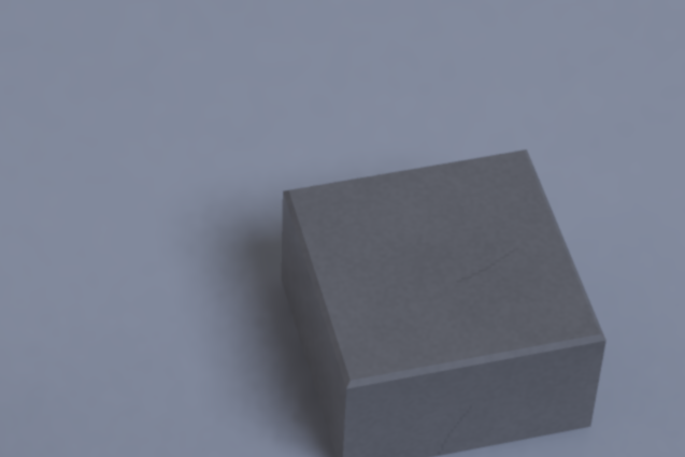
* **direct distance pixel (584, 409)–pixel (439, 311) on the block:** 1 in
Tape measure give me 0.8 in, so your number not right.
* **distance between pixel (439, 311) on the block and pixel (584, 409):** 0.8 in
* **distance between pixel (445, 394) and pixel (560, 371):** 0.5 in
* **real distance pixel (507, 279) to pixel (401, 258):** 0.4 in
